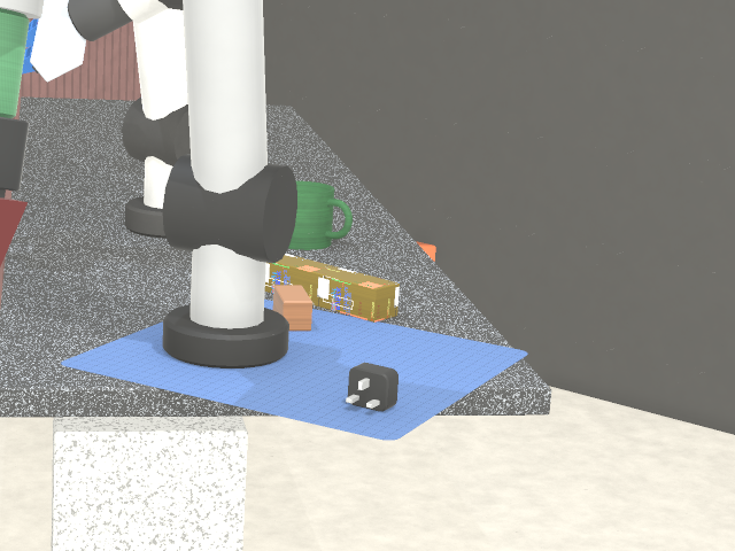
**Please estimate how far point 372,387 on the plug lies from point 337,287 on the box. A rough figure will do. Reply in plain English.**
Straight-line distance, point 372,387 on the plug to point 337,287 on the box: 0.3 metres.

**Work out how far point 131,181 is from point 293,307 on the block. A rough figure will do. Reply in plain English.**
A string stretched from point 293,307 on the block to point 131,181 would measure 0.8 metres.

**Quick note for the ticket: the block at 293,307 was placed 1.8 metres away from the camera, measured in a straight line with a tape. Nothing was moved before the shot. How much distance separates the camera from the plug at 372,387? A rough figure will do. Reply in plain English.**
The range from the camera to the plug at 372,387 is 1.6 metres.

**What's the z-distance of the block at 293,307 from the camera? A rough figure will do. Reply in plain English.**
The camera sees the block at 293,307 at a depth of 1.8 metres.

